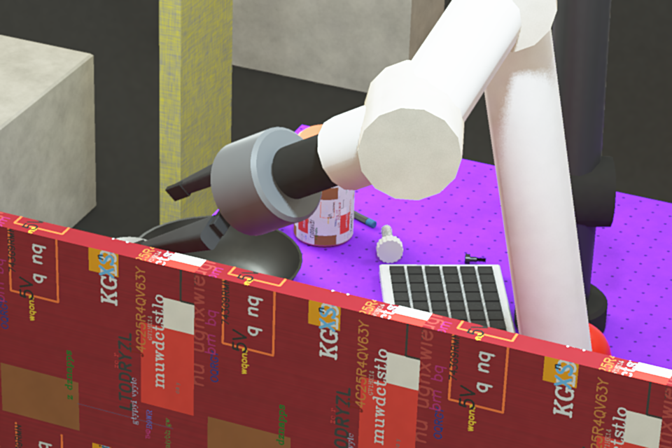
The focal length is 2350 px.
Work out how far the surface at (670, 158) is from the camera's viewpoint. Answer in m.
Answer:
4.49
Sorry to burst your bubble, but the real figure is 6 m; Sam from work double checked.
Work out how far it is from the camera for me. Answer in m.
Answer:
6
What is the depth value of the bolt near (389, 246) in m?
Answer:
3.4
